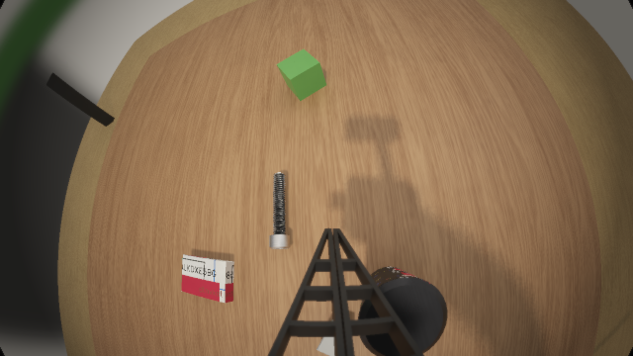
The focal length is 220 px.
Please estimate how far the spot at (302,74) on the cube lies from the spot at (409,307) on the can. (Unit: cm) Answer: Around 29.9 centimetres.
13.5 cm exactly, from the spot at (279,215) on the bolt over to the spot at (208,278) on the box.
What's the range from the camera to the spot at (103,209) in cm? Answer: Around 40.8 centimetres.
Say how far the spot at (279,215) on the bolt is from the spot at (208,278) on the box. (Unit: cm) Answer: 13.5 centimetres.
